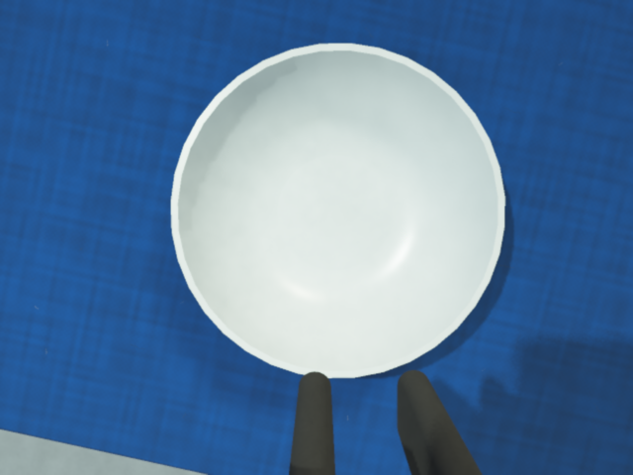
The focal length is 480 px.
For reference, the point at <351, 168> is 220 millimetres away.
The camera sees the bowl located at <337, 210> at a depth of 221 millimetres.
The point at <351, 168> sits 220 millimetres from the camera.
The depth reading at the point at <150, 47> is 220 millimetres.
